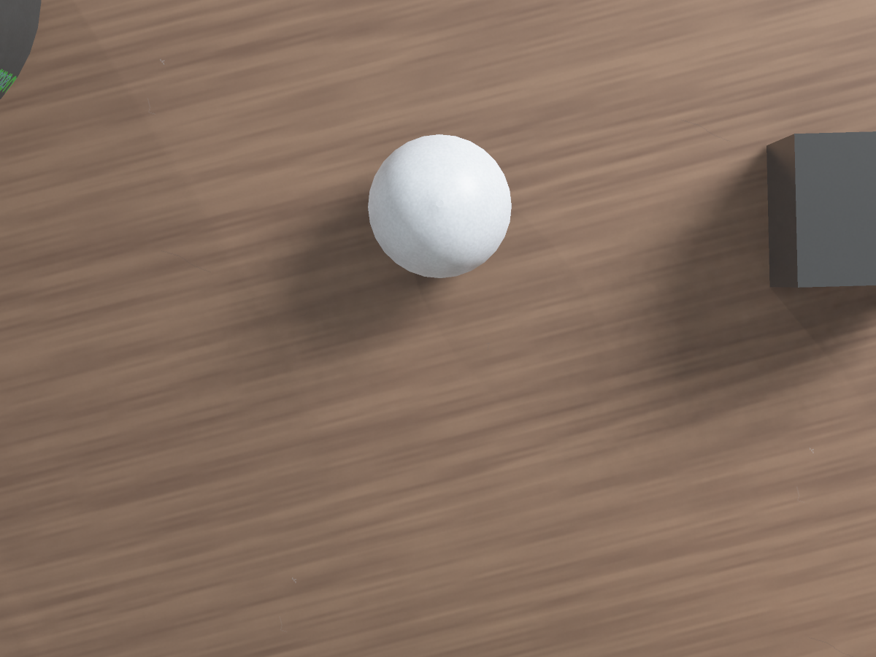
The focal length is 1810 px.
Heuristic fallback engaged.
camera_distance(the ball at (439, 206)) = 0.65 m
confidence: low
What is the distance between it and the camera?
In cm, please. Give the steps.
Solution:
True size ≈ 3.9 cm
Endpoints: (389, 256), (490, 155)
Apparent size = sqrt((490 - 389)^2 + (256 - 155)^2) = 143 px
Distance = focal length * true size / apparent size = 1810 * 3.9 / 143 = 49.4 cm
